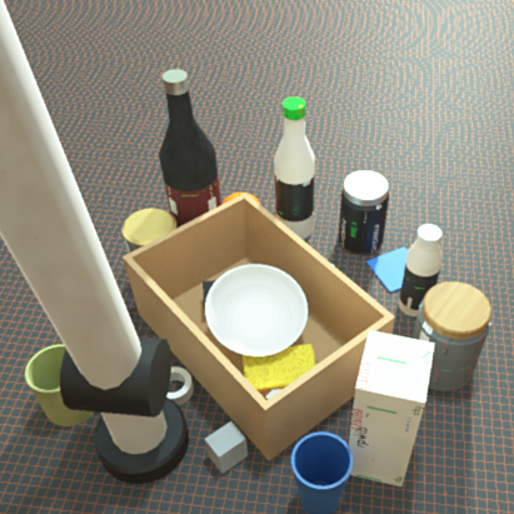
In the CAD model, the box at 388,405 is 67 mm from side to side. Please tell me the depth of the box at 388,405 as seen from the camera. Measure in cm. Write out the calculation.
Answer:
Real size = 6.7 cm (from the question)
Edges: (354, 402), (420, 415)
Size in the image = sqrt((420 - 354)^2 + (415 - 402)^2) = 67 px
Focal length: about 650 px
Distance = focal length * real size / size in the image = 650 * 6.7 / 67 = 65.0 cm
